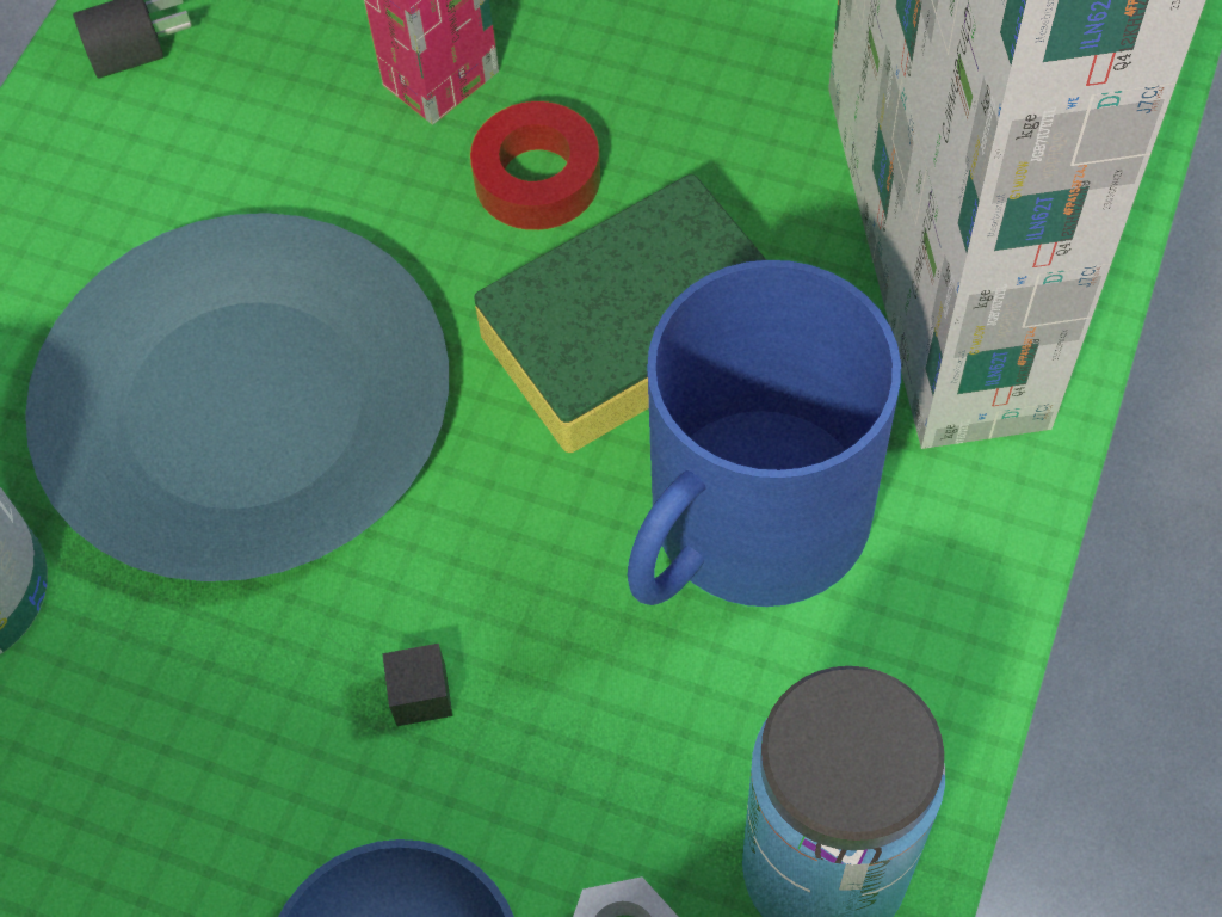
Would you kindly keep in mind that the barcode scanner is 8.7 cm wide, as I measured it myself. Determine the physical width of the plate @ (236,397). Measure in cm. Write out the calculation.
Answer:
Distance from the camera ≈ 78.7 cm
Endpoints: (35, 468), (439, 326)
Size in pixels = sqrt((439 - 35)^2 + (468 - 326)^2) = 428 px
Focal length ≈ 1860 px
Physical size = distance from the camera * size in pixels / focal length = 78.7 * 428 / 1860 = 18.1 cm
